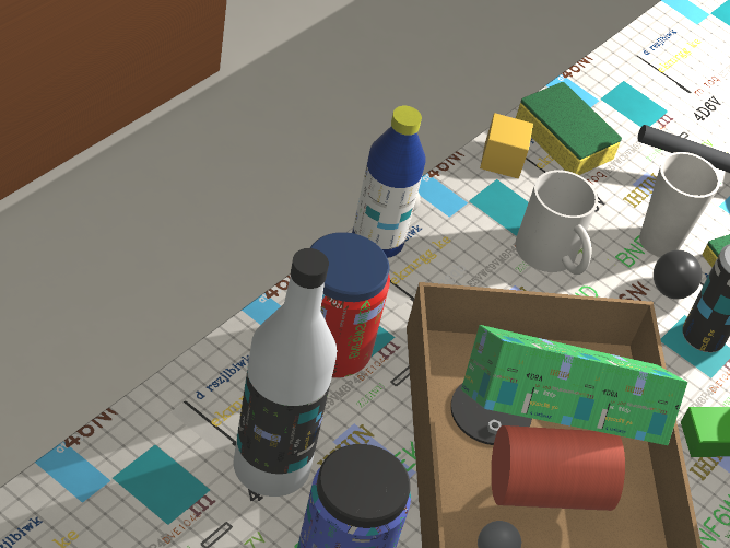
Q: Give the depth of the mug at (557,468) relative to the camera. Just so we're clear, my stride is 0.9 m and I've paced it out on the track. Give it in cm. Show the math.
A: Physical span ≈ 13.1 cm
Opposite edges: (491, 464), (624, 471)
Span in pixels = √((624 - 491)² + (471 - 464)²) = 133 px
Focal length ≈ 1480 px
Distance from the camera = focal length · physical span / span in pixels = 1480 · 13.1 / 133 = 145.8 cm
